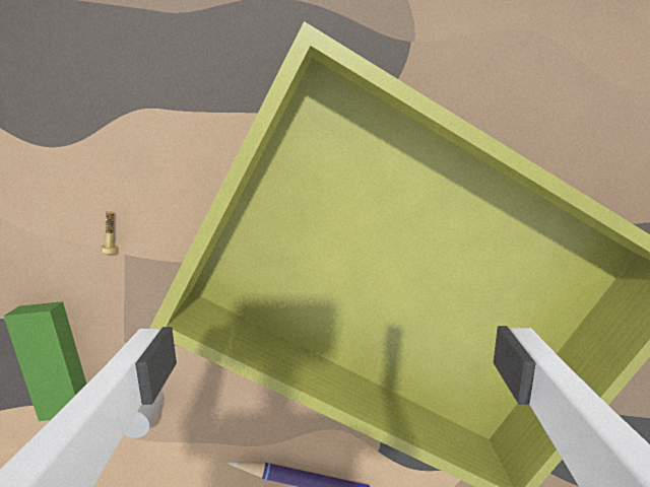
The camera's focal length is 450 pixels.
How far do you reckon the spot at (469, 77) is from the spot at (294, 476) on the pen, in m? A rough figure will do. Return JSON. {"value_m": 0.24}
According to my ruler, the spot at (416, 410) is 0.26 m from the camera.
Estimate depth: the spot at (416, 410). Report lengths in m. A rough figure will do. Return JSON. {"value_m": 0.26}
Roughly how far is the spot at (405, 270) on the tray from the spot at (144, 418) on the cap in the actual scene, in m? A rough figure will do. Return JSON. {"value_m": 0.16}
